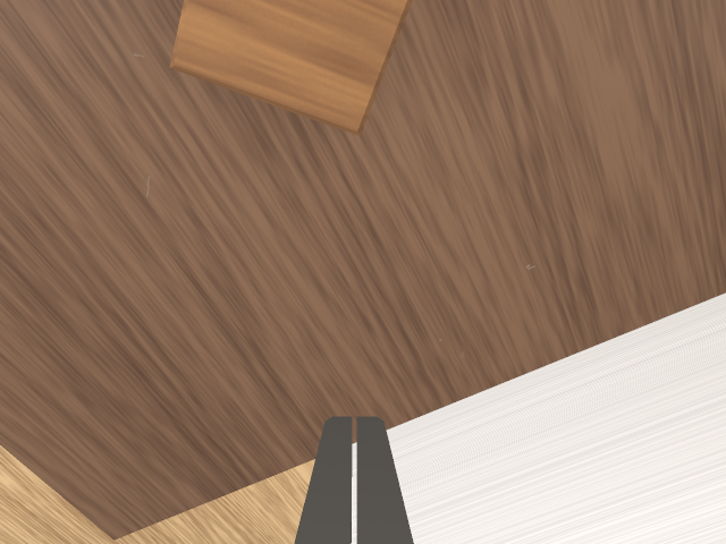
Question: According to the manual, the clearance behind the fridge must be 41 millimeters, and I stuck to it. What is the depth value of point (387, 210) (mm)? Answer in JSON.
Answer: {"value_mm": 231}

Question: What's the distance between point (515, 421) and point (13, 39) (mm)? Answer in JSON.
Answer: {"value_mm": 604}

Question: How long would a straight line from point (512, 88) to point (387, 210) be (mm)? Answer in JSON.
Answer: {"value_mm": 66}

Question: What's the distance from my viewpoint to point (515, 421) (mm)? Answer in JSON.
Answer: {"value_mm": 654}

